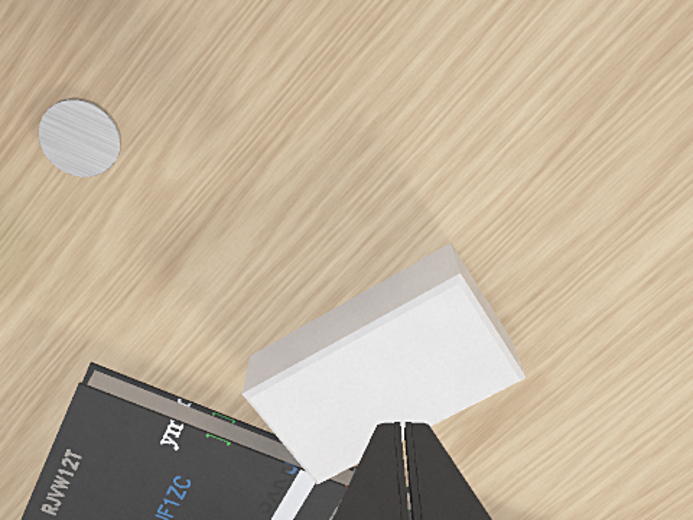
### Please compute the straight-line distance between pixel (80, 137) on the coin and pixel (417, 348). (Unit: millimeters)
100 millimetres.

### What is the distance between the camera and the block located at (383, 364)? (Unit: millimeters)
197 millimetres.

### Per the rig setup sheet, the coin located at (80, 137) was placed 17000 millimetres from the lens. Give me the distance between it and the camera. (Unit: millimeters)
17000 millimetres can't be right. It looks like about 192 millimetres.

